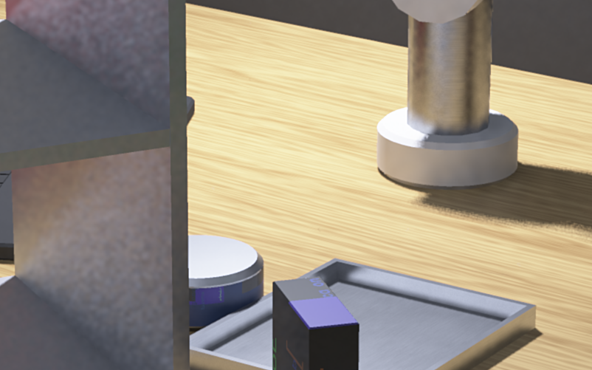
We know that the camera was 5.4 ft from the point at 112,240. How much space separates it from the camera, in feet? 5.4 ft.
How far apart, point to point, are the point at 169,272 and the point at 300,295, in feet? 0.3 ft.
